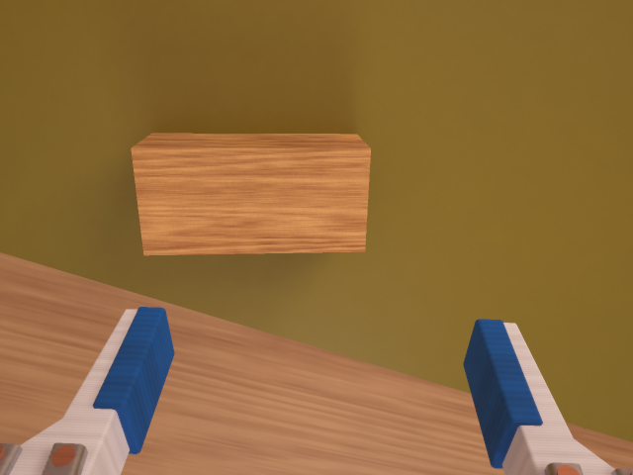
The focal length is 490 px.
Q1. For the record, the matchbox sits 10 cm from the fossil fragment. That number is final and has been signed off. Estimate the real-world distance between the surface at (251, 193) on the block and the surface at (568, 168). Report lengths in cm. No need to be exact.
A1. 15

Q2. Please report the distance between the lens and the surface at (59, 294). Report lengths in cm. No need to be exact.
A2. 22

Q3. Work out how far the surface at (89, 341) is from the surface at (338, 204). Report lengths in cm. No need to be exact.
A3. 14

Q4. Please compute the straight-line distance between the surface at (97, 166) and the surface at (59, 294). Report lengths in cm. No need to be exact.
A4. 6

